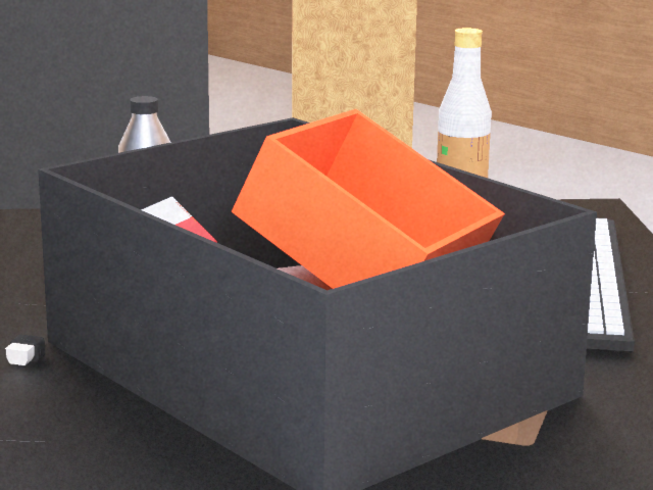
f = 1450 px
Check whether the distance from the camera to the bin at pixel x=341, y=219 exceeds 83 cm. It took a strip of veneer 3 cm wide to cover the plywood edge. Yep.
